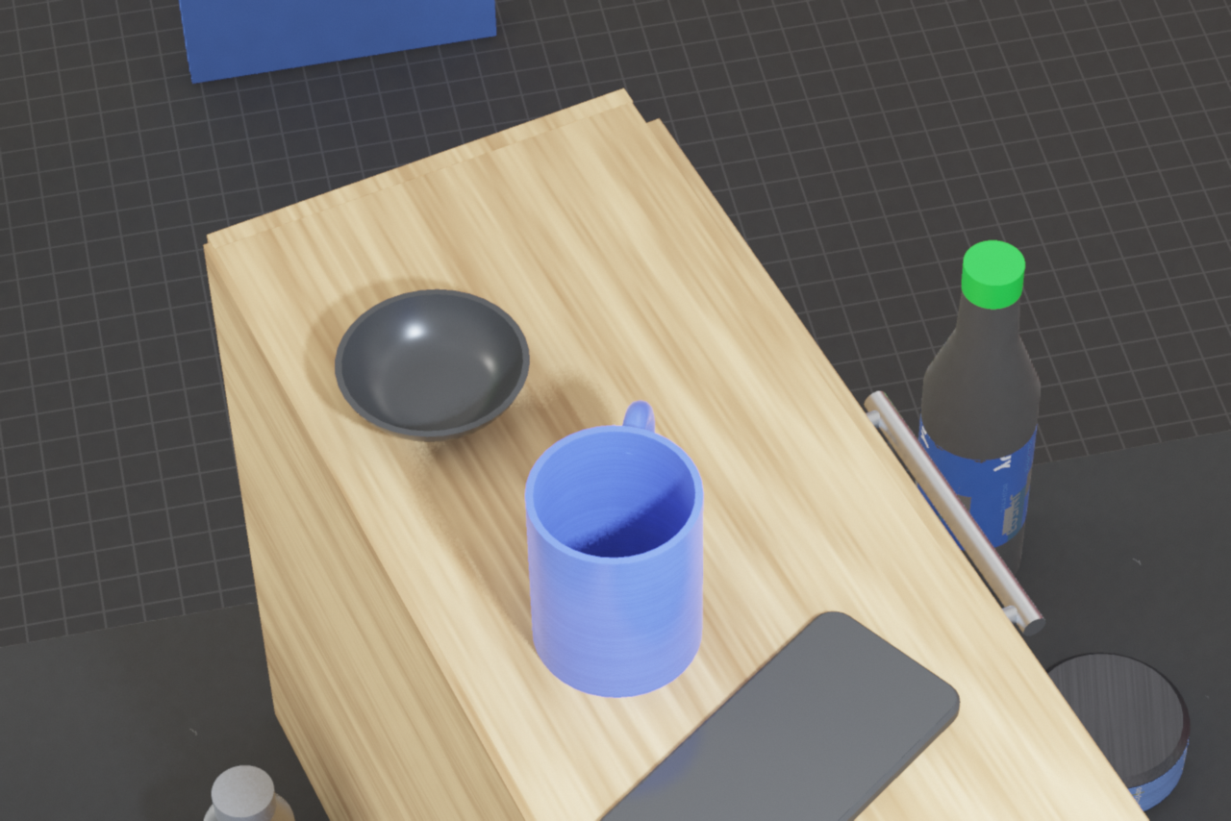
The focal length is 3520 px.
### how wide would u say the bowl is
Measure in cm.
Somewhere near 8 centimetres.

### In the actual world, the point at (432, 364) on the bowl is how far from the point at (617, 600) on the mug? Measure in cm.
20 centimetres

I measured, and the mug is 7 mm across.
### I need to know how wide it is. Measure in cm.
Roughly 7 centimetres. The 7 mm figure must have the wrong number or unit.

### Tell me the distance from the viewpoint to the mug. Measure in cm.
It's roughly 136 centimetres from the lens.

